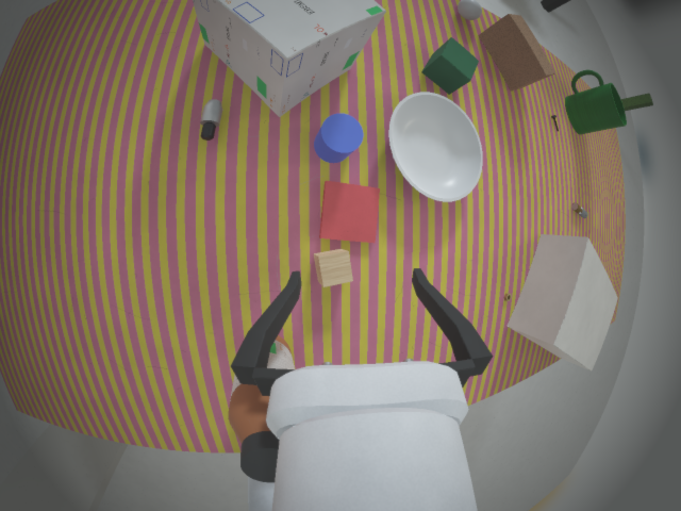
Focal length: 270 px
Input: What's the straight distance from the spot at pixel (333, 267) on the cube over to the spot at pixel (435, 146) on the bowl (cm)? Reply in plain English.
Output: The distance is about 16.5cm.
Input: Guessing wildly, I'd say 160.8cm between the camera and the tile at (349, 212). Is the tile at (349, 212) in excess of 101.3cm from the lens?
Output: no
